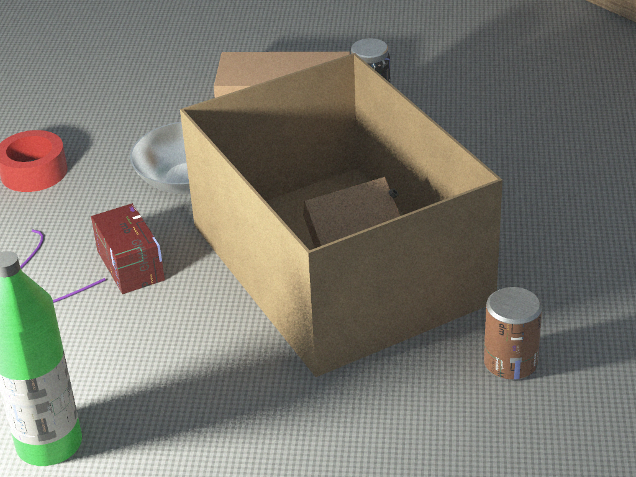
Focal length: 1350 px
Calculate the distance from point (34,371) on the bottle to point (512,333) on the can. approx 0.62 m
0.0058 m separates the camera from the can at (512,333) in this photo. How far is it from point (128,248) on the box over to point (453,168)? That's roughly 0.49 m.
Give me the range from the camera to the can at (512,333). That 0.0058 m doesn't fit this picture. I'd estimate 1.78 m.
